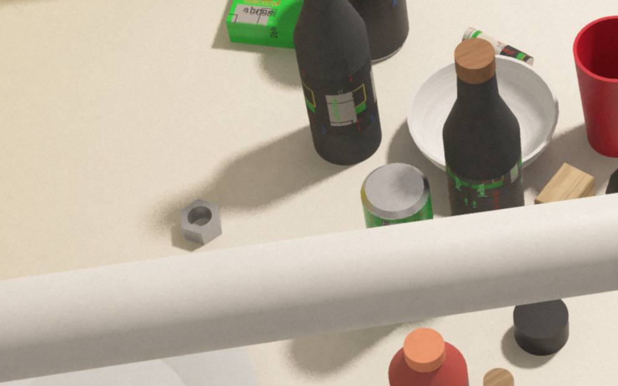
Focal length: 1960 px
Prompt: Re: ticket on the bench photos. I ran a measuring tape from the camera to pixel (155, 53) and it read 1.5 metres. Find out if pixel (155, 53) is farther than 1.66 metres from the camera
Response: no

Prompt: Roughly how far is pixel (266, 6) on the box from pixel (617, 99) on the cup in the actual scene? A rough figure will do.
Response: 0.3 metres

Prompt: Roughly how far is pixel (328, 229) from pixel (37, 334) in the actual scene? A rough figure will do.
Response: 0.51 metres

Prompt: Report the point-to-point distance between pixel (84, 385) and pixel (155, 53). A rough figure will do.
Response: 0.3 metres

